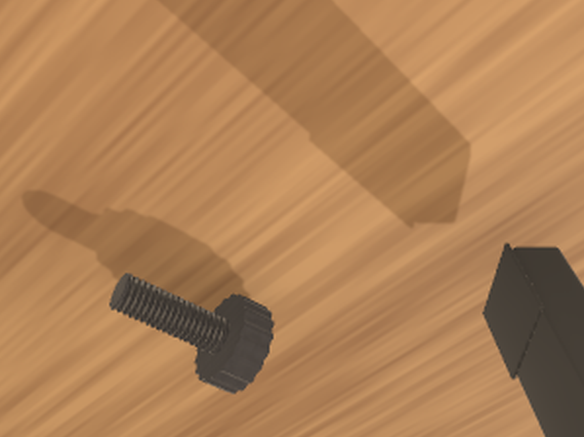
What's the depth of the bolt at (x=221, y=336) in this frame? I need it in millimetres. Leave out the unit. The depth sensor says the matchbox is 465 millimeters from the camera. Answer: 133
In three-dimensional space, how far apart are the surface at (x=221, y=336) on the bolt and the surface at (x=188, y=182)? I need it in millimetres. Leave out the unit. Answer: 32
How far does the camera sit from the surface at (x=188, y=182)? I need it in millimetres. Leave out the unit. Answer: 124
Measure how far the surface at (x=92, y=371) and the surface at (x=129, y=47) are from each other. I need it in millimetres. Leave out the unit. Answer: 82
